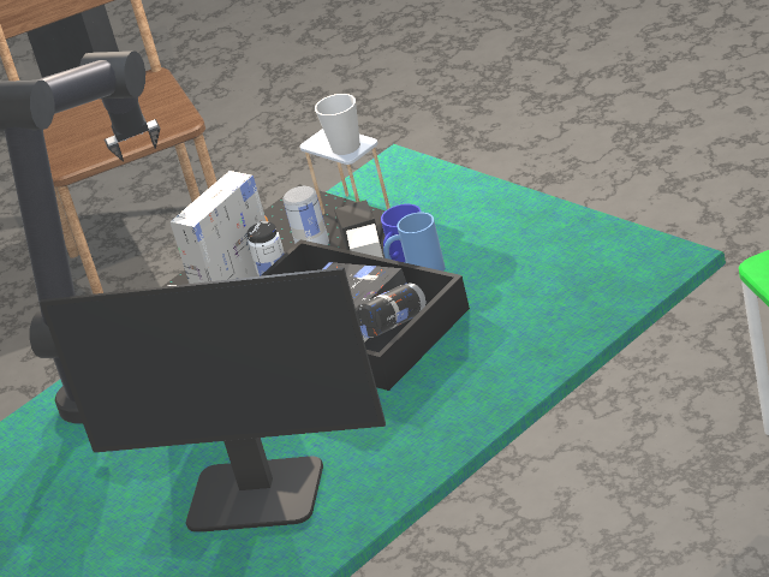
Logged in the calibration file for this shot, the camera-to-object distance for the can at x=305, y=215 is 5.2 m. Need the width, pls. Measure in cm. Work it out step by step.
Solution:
Distance = 520.0 cm (given)
Opposite edges: (288, 222), (321, 213)
Size in pixels = √((321 − 288)² + (222 − 213)²) = 34 px
Focal length ≈ 2290 px
True size = distance × size in pixels ÷ focal length = 520.0 × 34 ÷ 2290 = 7.7 cm
